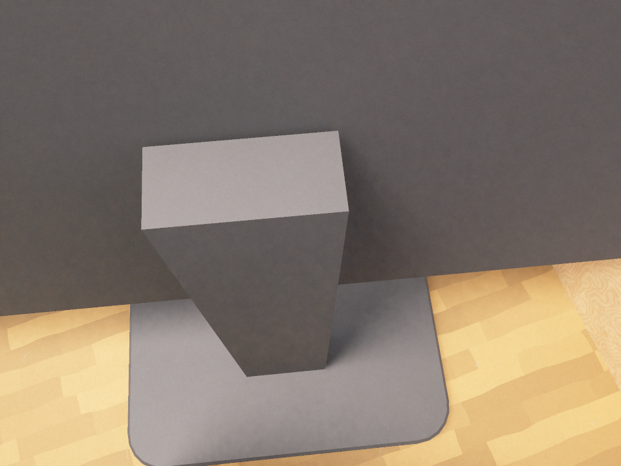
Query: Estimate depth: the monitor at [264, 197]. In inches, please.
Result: 6.1 in.
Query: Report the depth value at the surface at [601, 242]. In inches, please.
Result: 11.2 in.
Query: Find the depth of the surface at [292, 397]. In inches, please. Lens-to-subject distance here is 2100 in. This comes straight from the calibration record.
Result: 2100 in can't be right. It looks like about 15.6 in.
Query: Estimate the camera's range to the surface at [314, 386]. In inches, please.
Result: 15.8 in.
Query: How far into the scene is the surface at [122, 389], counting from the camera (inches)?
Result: 16.1 in.
